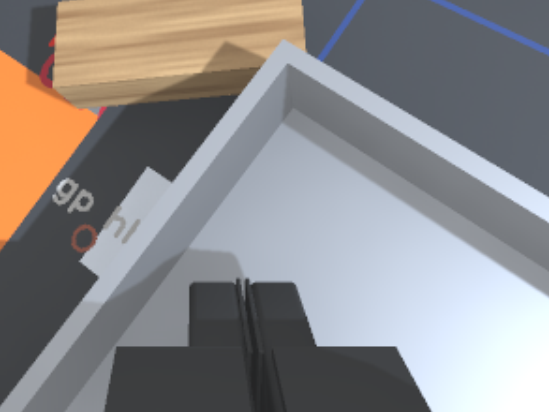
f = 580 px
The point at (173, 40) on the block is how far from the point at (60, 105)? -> Approx. 3.7 centimeters
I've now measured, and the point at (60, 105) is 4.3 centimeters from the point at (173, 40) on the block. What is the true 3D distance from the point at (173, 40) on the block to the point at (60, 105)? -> 4.3 centimeters
